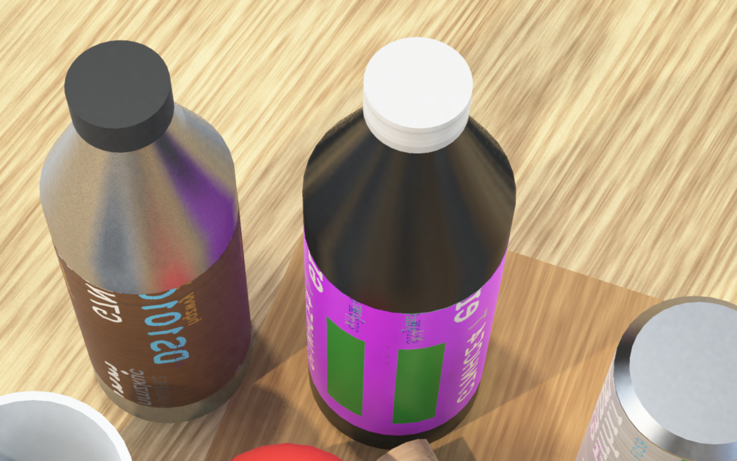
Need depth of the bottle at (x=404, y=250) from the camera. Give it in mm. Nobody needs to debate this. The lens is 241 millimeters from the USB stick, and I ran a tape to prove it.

478

